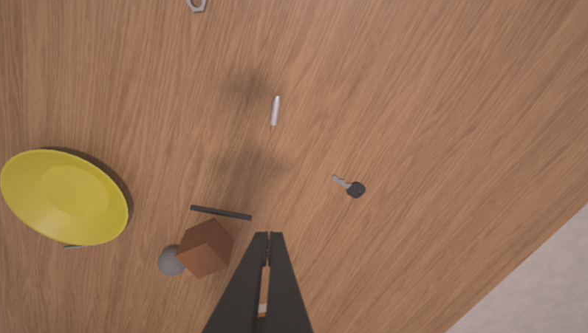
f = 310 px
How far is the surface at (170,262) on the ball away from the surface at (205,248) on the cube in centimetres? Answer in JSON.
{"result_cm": 7.2}
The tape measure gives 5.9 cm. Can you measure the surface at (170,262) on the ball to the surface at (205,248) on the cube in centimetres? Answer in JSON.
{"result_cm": 5.9}
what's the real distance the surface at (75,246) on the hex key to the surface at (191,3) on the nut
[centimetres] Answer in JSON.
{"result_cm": 31.2}
